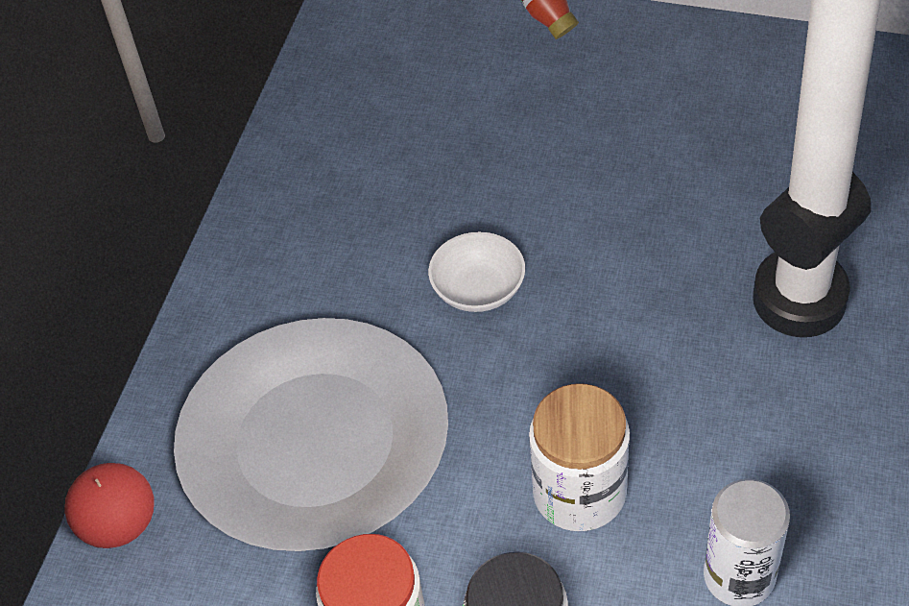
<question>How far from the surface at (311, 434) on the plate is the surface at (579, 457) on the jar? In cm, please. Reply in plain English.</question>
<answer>The distance is about 30 cm.</answer>
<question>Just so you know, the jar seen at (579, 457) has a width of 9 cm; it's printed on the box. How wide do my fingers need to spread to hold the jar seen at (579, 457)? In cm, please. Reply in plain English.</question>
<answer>Based on your figure, 9 cm.</answer>
